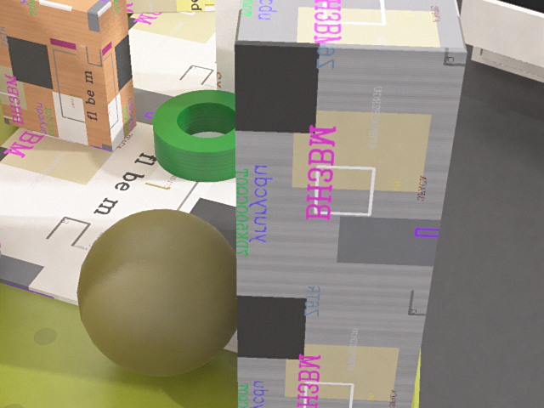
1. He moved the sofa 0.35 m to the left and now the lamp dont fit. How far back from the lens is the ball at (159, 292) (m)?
0.37
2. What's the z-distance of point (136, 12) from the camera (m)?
0.65
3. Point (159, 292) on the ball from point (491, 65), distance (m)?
1.75
